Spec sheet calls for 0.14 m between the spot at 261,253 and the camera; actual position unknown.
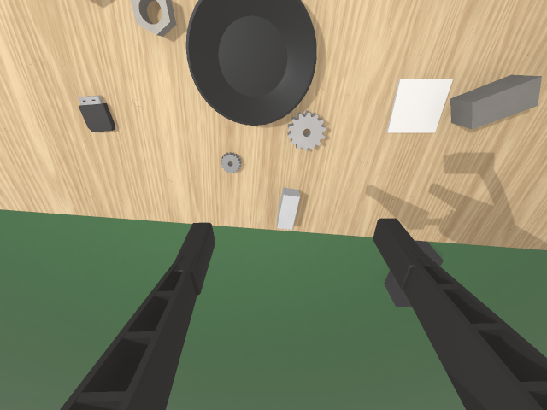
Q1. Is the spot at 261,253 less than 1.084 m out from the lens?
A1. nope

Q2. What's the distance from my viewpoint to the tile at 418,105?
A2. 0.331 m

